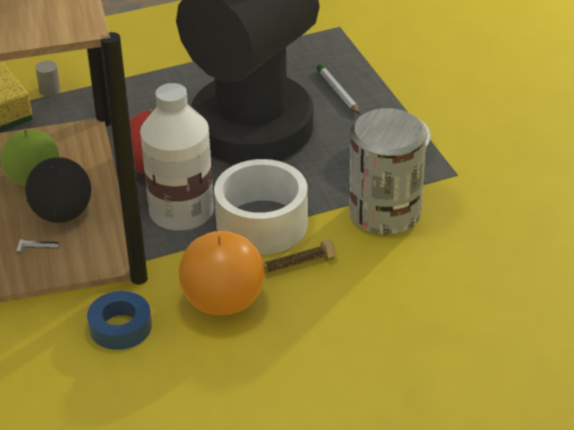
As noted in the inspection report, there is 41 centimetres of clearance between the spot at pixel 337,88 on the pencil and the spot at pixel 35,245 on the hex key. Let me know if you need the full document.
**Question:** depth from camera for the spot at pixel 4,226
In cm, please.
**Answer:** 138

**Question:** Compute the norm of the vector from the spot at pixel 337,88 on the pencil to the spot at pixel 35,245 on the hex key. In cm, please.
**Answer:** 41

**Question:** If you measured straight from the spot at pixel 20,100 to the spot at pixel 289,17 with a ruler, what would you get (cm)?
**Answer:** 33

